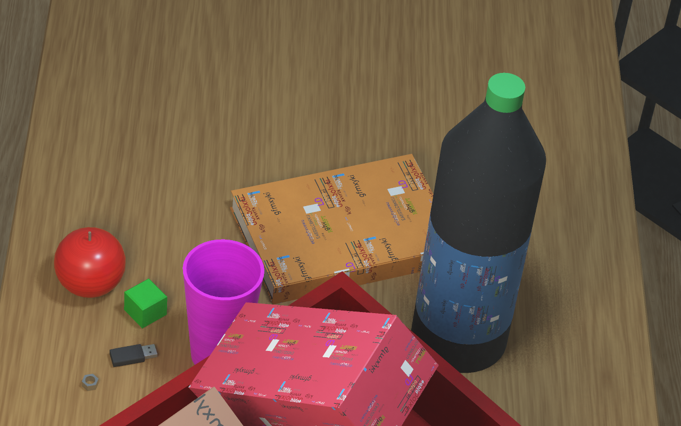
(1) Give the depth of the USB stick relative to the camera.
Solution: 1.84 m.
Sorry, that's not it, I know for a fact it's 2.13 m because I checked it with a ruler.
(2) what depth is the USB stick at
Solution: 2.13 m.
